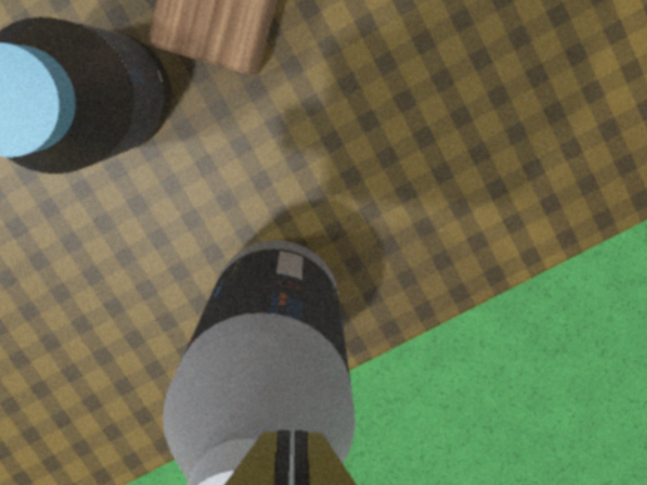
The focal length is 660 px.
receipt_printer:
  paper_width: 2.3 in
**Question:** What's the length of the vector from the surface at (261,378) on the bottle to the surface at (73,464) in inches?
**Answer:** 7.5 in.

